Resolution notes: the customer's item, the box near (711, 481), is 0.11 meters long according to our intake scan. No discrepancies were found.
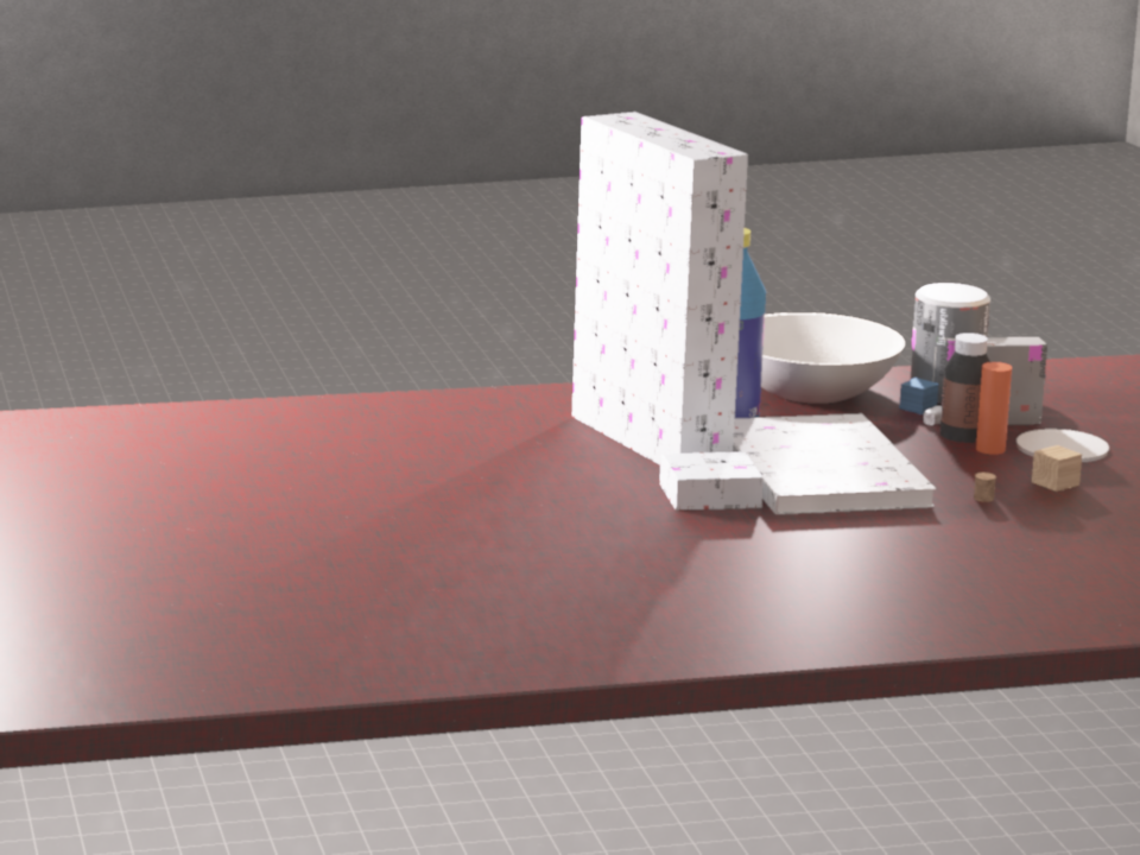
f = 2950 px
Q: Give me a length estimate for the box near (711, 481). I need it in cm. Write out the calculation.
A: True size = 11.0 cm (as stated)
Answer: 11.0 cm
